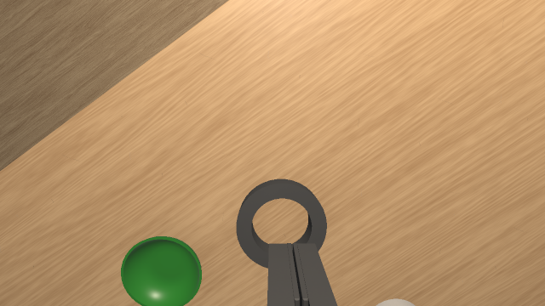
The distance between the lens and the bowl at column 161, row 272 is 30.8 centimeters.
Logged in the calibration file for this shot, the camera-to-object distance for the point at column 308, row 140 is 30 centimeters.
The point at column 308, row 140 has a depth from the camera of 30 centimeters.
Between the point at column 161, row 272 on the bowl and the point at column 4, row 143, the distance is 137.2 centimeters.
